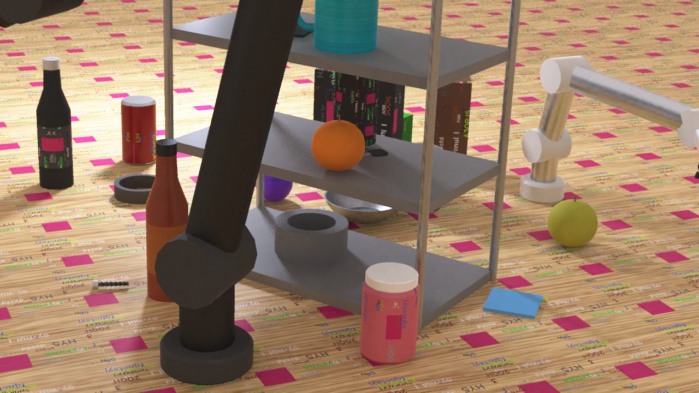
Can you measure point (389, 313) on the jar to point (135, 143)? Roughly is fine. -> Roughly 3ft in a straight line.
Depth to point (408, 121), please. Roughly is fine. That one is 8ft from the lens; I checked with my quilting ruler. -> The camera is 8ft from point (408, 121).
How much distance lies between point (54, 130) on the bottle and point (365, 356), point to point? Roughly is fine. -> It comes to 3ft.
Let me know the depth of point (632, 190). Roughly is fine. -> The depth is 8ft.
